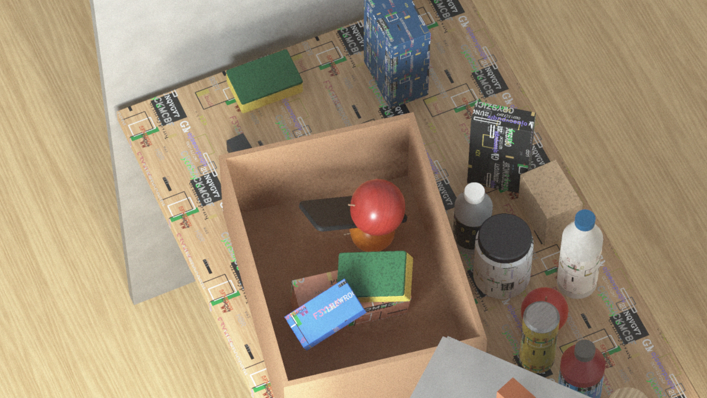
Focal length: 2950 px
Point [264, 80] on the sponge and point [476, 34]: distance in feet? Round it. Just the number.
1
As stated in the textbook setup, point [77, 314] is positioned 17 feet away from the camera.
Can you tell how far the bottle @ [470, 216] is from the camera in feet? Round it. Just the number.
14
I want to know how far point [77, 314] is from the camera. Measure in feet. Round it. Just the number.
17
